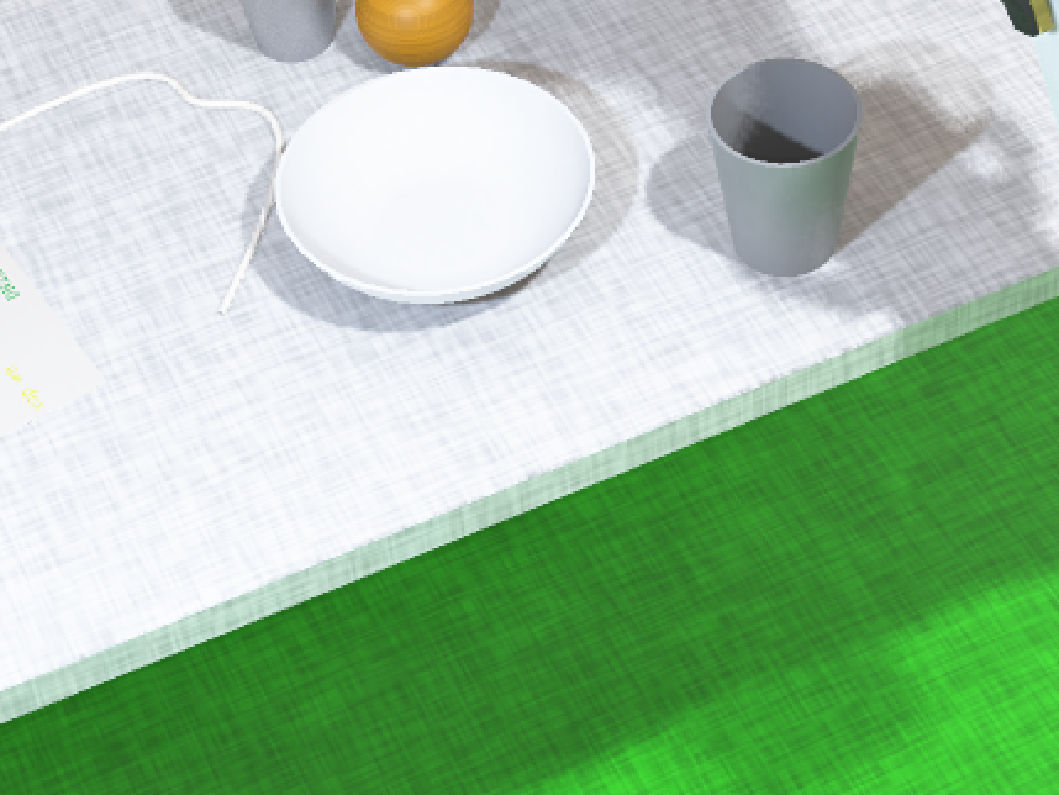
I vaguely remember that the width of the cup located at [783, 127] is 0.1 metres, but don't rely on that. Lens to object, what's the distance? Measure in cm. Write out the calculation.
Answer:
Actual size ≈ 7.5 cm
Endpoints: (717, 167), (850, 167)
Size in the image = 850 − 717 = 133 px
Focal length ≈ 3120 px
Depth = focal length × actual size ÷ size in the image = 3120 × 7.5 ÷ 133 = 175.9 cm
